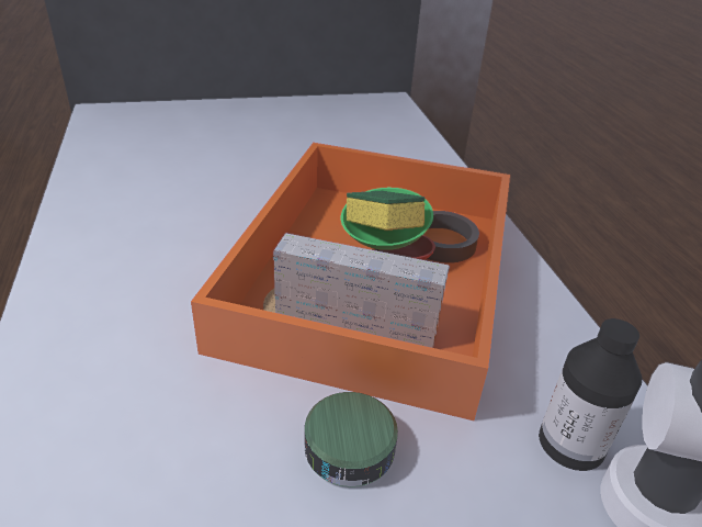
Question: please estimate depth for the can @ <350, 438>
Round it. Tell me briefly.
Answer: I'd estimate 21 inches.

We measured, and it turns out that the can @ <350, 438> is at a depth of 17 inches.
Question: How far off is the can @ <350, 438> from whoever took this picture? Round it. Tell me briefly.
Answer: The camera is 17 inches from the can @ <350, 438>.

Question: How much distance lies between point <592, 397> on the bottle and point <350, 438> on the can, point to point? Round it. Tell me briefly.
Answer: Straight line: 7 inches.

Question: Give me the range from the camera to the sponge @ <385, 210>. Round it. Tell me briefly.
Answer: 22 inches from the camera.

